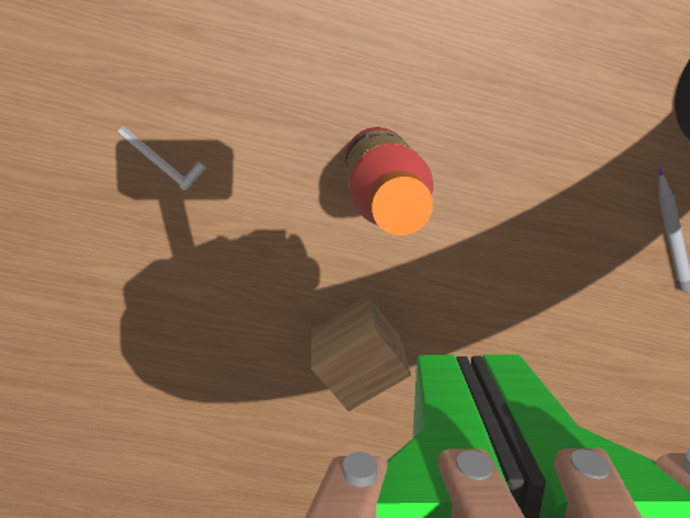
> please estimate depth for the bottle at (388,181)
~23.2 cm.
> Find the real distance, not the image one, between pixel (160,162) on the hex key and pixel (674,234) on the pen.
~38.1 cm.
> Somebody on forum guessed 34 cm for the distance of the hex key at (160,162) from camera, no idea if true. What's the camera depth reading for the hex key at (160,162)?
~33.2 cm.
